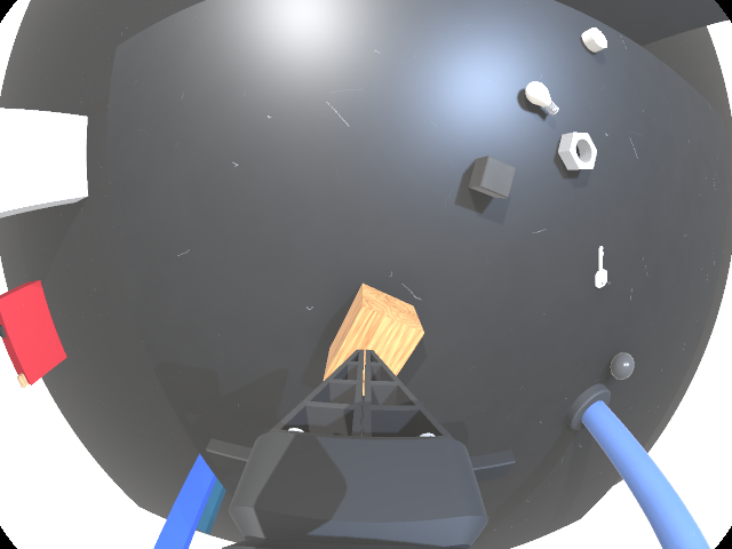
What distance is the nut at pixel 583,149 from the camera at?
Somewhere near 20.9 centimetres.
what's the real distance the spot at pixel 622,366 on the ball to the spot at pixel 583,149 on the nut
I'd say 31.5 centimetres.
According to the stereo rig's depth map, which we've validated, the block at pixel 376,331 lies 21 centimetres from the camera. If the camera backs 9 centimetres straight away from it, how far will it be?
Going by the figure you gave, it's 30 centimetres.
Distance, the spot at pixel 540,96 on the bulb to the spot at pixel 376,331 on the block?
It comes to 25.9 centimetres.
